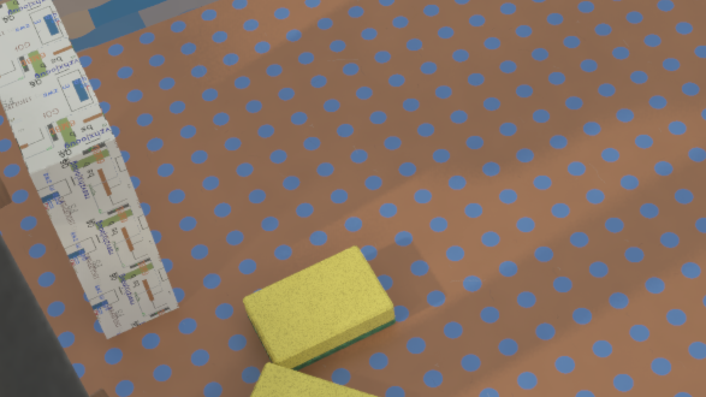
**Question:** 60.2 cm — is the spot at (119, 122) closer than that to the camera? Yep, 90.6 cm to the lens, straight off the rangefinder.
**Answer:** No.

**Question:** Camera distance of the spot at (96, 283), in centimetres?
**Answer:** 76.8

